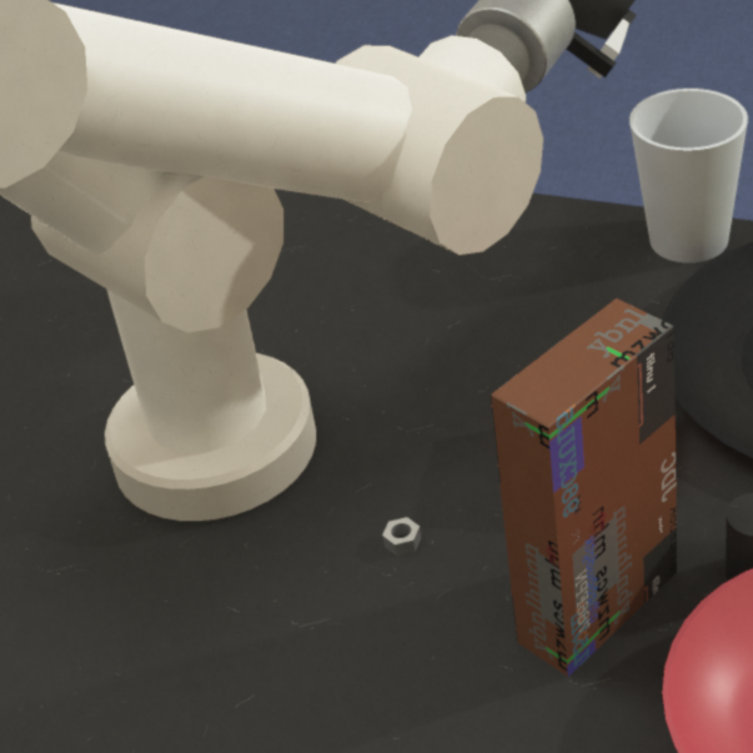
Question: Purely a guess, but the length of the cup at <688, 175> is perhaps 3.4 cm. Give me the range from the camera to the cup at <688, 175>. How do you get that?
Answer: True size ~ 12.3 cm
Edge pixels: (666, 257), (693, 89)
Size in the image = sqrt((693 - 666)**2 + (257 - 89)**2) = 170 px
Focal length ~ 1540 px
Distance = focal length * true size / size in the image = 1540 * 12.3 / 170 = 111.4 cm
